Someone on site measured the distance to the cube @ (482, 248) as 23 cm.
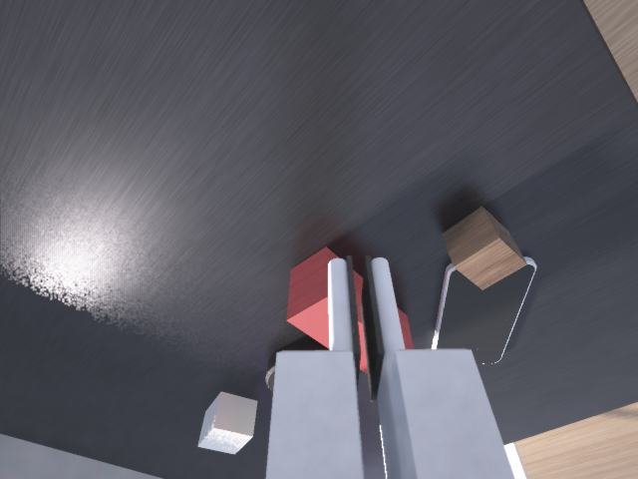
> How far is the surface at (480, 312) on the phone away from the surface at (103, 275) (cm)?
roughly 29.4 cm
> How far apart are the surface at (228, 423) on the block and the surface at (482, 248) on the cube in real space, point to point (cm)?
roughly 30.2 cm
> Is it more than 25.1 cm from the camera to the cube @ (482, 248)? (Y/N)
N
